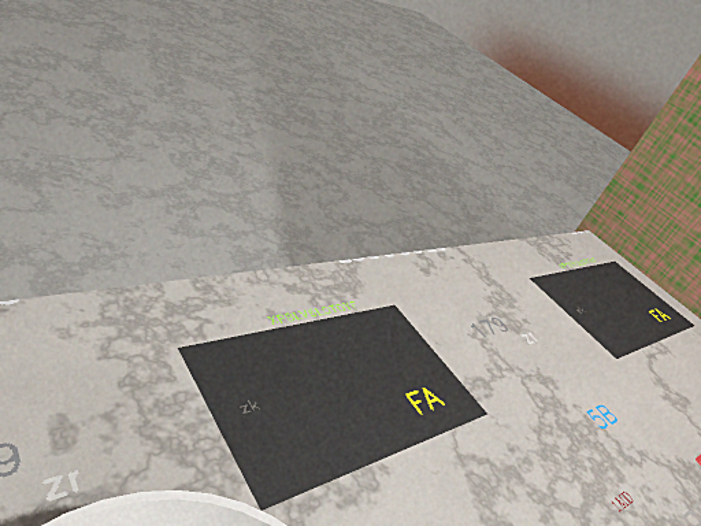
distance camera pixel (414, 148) That's 110.9 in.
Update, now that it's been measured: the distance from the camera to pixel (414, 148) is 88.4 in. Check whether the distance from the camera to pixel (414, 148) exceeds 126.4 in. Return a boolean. False
